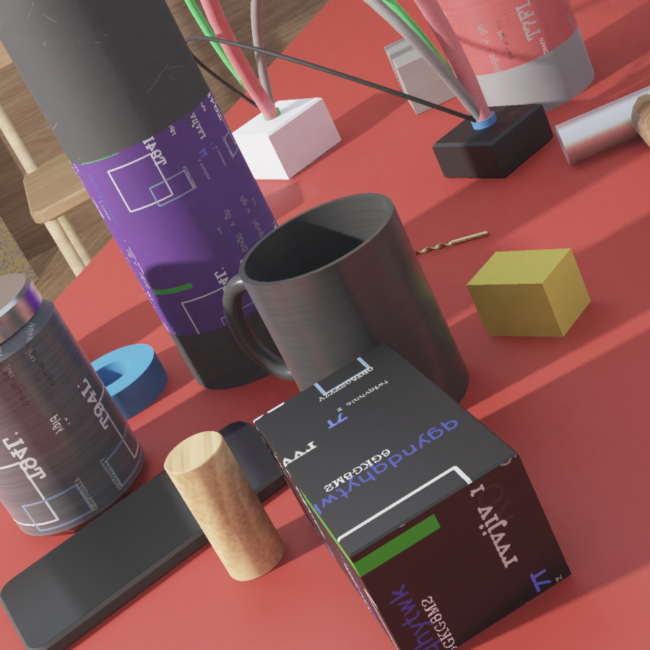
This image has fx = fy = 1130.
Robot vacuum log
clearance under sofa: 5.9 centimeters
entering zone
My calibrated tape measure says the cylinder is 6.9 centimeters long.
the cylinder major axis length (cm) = 6.9
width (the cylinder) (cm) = 2.8
